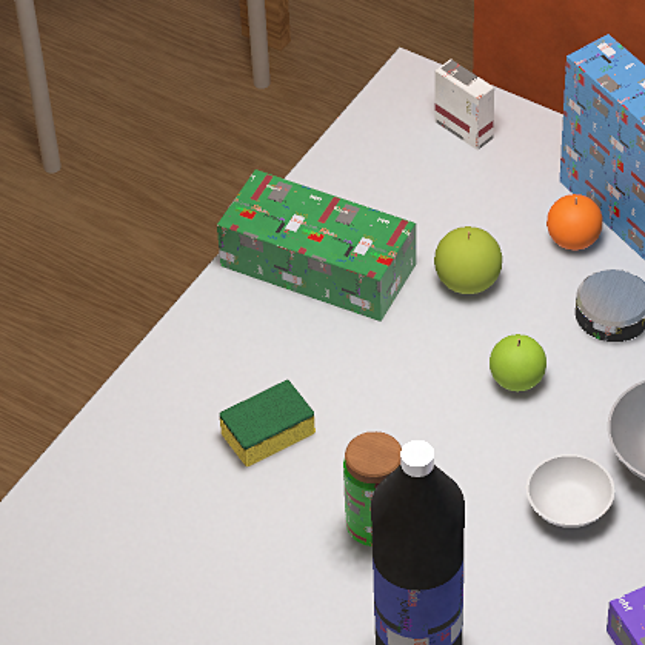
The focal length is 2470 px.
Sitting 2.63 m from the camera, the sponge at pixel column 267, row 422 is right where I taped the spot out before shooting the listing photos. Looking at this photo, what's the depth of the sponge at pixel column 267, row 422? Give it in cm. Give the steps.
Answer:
Distance = 263.0 cm (your figure)
There's nothing to calculate: the depth is 263.0 cm.
